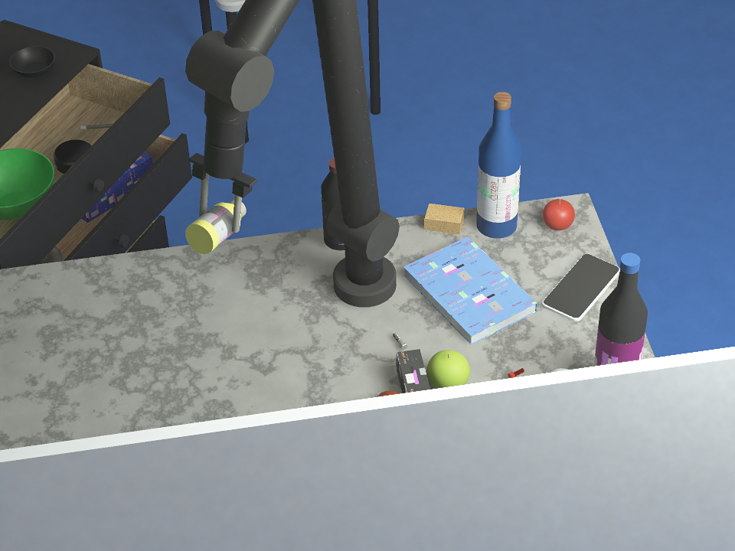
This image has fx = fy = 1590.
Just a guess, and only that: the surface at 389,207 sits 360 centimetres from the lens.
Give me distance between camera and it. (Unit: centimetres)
416 centimetres.
